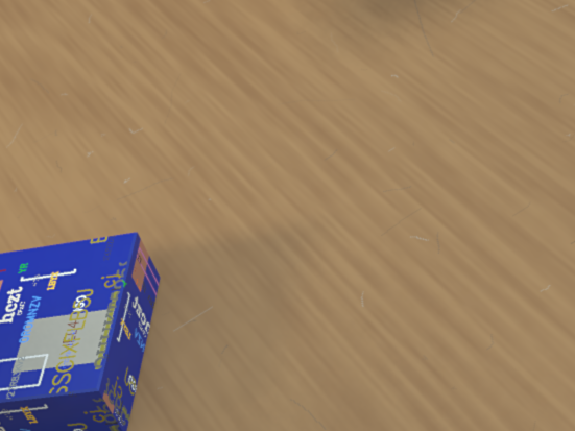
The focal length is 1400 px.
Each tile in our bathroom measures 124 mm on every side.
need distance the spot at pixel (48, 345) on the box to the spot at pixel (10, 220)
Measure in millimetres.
approx 123 mm
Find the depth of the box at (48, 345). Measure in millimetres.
507 mm or so.
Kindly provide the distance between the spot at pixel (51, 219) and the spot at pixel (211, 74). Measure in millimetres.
They're about 105 mm apart.
